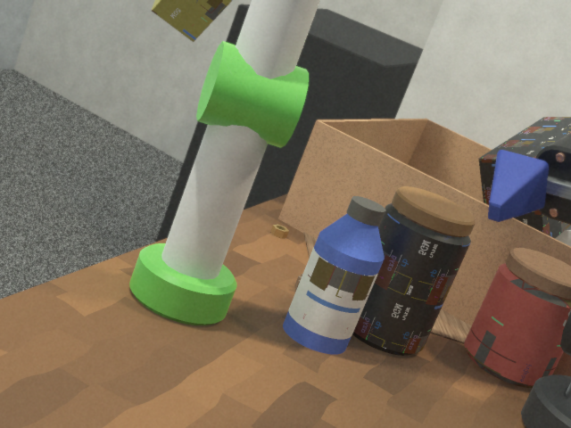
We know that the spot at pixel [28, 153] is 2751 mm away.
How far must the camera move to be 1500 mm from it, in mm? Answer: 1251 mm.
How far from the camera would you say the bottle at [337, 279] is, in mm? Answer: About 652 mm.
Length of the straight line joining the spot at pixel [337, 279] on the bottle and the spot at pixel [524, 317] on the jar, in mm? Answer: About 141 mm.
